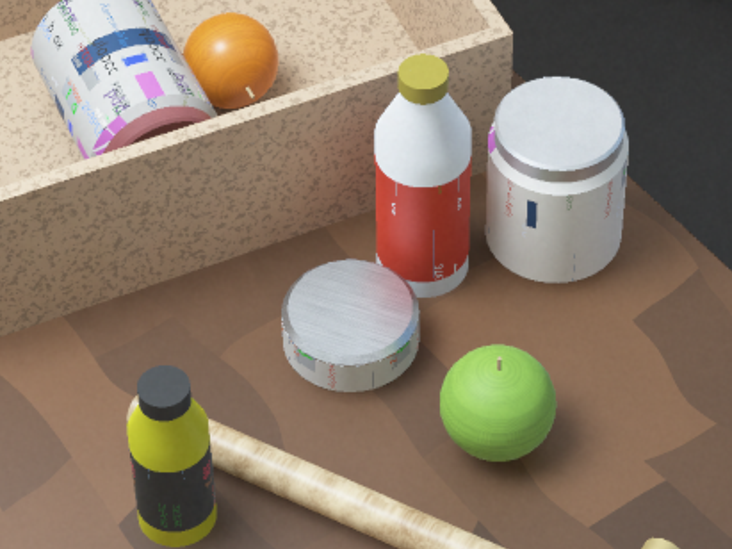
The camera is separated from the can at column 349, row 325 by 1.66 meters.
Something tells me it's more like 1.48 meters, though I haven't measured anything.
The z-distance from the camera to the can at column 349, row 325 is 1.66 meters.
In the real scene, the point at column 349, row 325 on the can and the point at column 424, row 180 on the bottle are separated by 0.1 meters, point to point.
